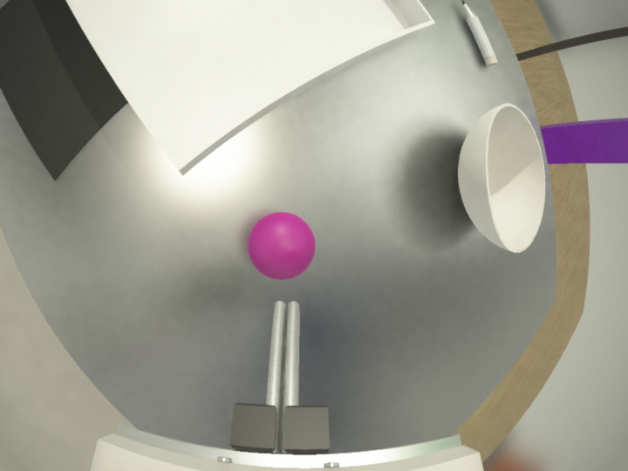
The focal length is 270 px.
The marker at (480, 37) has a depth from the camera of 0.257m.
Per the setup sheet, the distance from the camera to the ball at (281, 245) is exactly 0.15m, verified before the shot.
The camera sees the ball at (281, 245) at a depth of 0.15m.
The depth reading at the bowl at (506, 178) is 0.276m.
